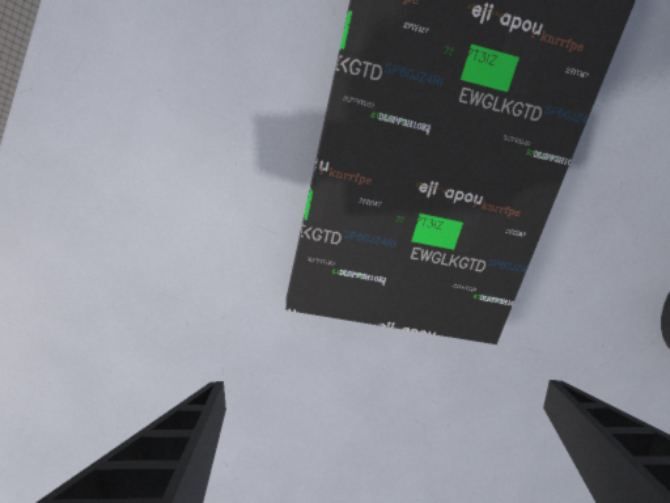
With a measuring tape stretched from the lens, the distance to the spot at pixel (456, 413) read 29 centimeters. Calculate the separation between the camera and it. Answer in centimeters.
29 cm
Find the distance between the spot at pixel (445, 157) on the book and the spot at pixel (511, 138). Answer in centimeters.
3.3 cm
